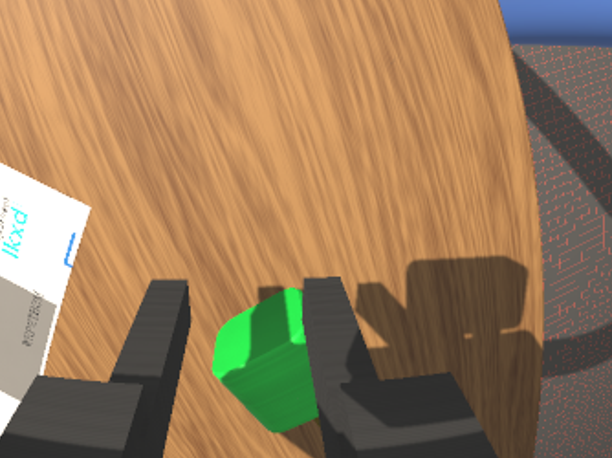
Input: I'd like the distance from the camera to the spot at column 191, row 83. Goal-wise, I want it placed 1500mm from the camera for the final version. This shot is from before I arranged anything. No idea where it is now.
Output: approx. 142mm
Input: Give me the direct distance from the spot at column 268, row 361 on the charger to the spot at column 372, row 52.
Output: approx. 112mm
